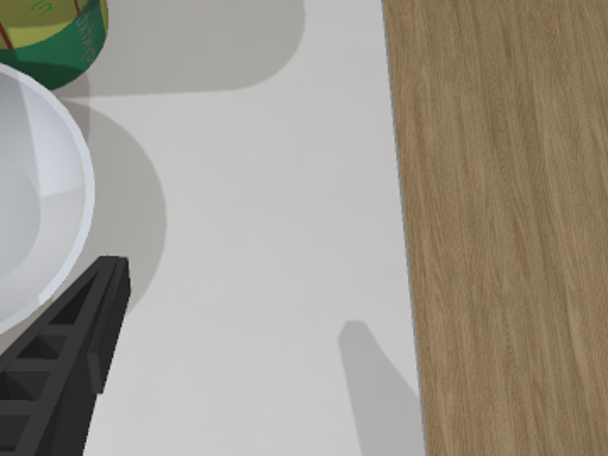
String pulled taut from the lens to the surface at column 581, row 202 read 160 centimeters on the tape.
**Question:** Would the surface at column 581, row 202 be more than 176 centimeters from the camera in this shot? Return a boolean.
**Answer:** false

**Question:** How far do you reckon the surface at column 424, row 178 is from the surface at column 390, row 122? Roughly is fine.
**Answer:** approx. 125 centimeters

